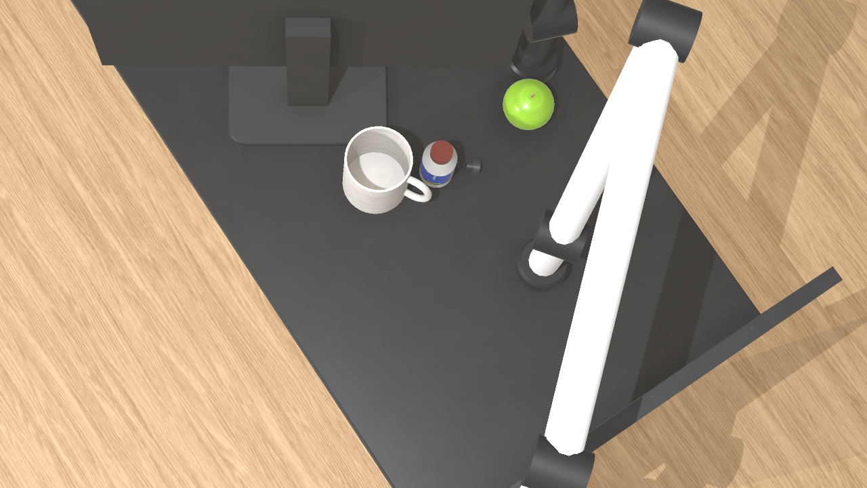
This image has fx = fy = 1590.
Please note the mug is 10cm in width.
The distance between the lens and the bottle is 207cm.
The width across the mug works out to 10cm.
